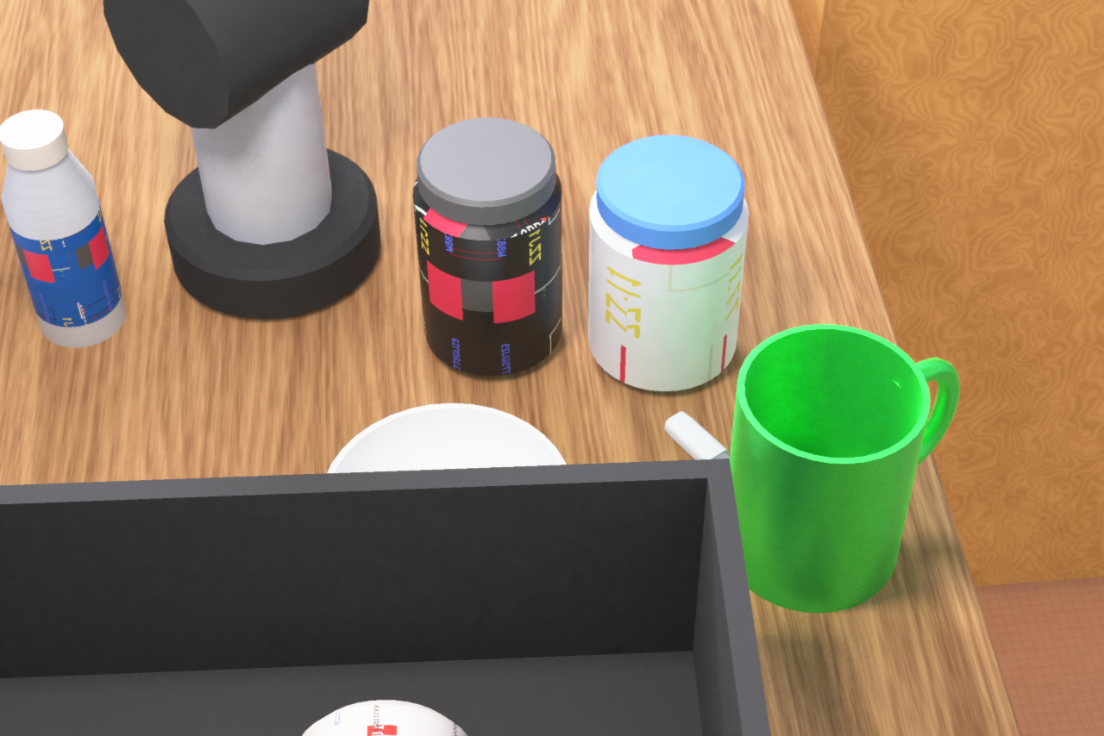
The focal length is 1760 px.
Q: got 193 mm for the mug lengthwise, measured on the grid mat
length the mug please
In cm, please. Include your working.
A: True size ≈ 19.3 cm (from the question)
No estimate is needed, so the answer is 19.3 cm.
